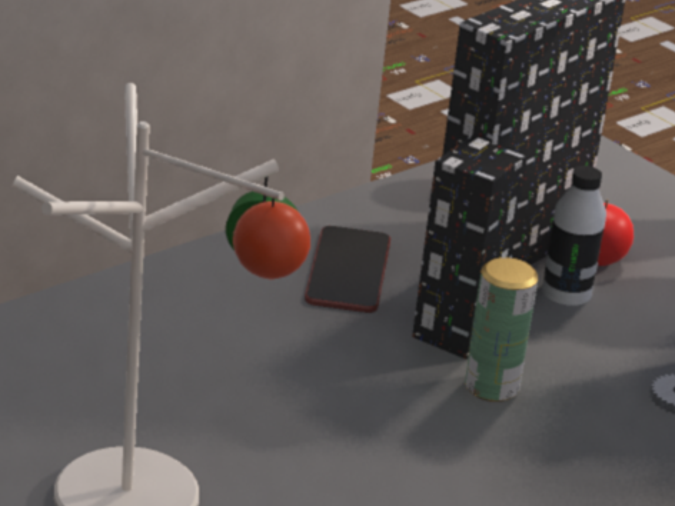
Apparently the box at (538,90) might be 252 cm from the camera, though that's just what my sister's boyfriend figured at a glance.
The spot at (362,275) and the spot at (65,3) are 52 cm apart.
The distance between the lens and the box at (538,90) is 196 cm.
